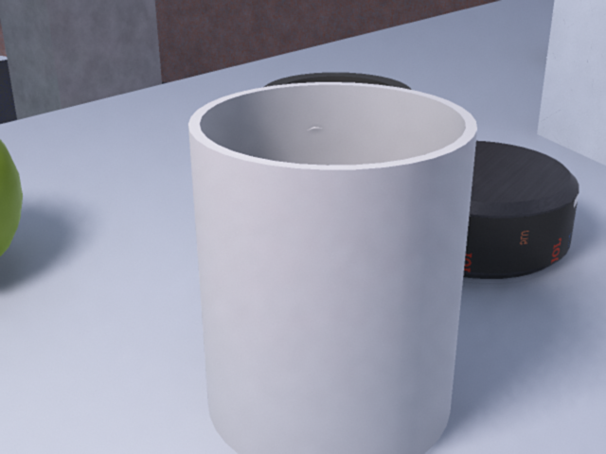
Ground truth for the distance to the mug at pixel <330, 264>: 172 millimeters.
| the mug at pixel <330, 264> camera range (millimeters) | 172 |
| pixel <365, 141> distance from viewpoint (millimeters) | 230 |
